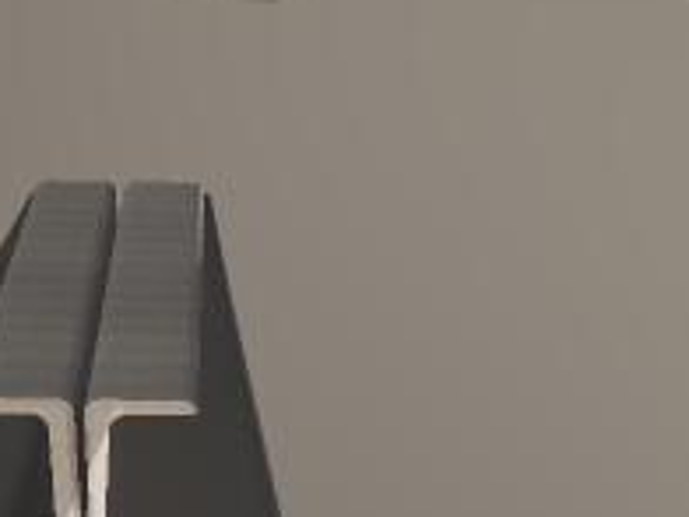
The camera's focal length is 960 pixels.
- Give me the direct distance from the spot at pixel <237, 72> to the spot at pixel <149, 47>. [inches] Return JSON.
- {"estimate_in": 0.6}
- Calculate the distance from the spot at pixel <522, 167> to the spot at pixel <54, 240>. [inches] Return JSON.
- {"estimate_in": 3.7}
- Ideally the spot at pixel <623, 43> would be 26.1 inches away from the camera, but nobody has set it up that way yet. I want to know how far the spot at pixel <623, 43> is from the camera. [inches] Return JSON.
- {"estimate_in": 6.2}
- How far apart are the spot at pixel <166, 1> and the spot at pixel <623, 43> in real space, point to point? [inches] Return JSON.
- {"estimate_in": 2.9}
